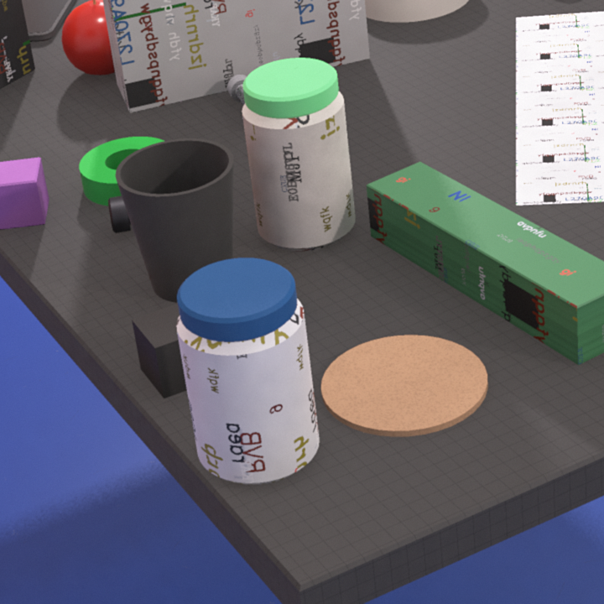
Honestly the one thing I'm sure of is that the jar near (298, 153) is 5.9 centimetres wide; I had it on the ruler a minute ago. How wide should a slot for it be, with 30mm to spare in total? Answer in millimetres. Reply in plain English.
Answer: Going by the figure you gave, it's 89mm.
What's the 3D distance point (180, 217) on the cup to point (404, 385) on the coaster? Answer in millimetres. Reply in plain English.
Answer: Straight line: 162mm.
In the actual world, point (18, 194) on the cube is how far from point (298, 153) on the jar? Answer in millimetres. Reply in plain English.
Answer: 202mm
